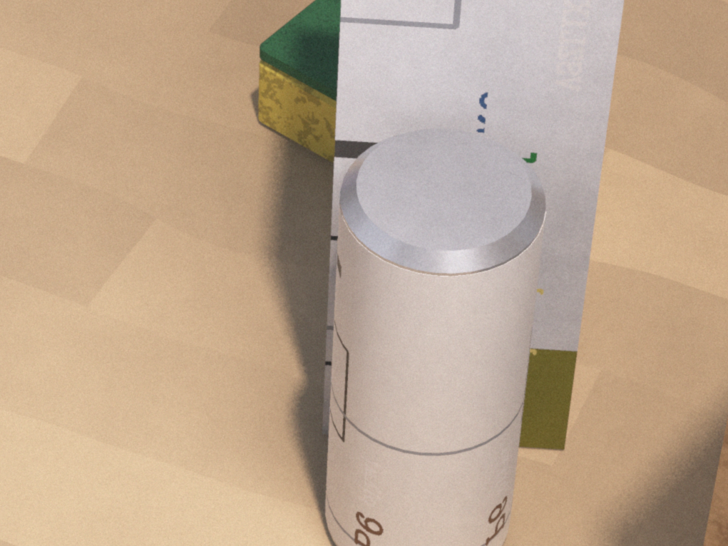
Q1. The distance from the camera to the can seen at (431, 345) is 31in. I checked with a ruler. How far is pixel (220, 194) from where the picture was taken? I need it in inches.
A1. 38.3in

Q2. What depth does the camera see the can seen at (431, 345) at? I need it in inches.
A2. 31in

